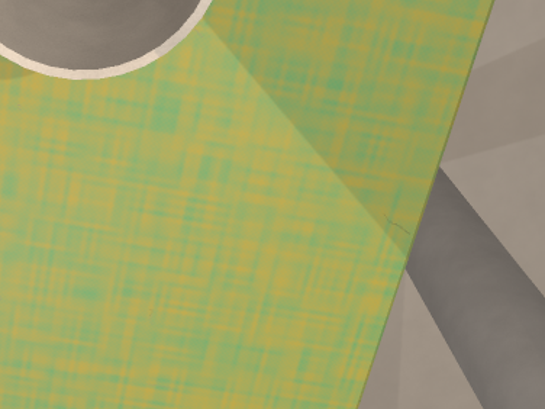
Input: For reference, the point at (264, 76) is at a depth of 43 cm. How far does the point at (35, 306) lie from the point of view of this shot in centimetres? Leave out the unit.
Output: 45.9
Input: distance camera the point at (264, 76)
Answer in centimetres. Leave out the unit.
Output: 43
